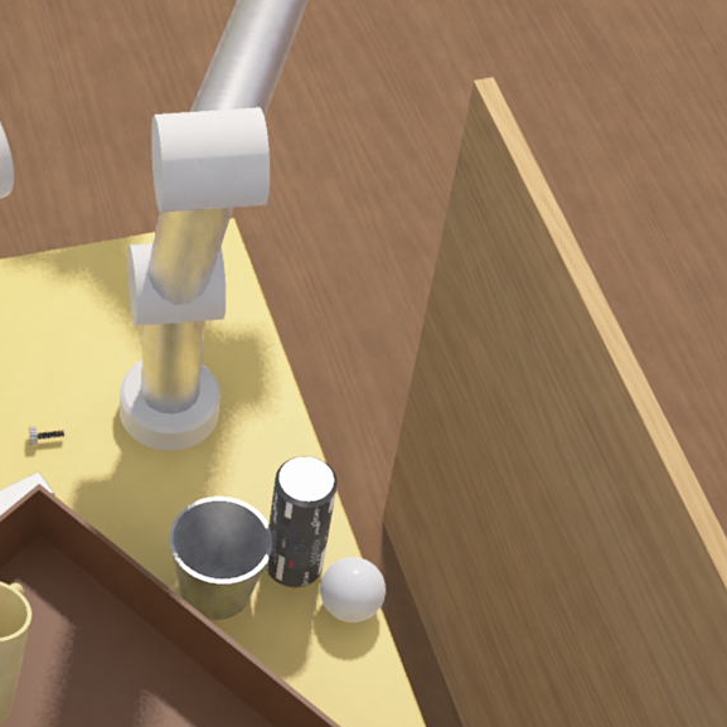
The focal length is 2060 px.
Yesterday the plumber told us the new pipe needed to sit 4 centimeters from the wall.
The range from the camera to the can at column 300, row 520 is 175 centimeters.
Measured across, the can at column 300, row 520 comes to 5 centimeters.
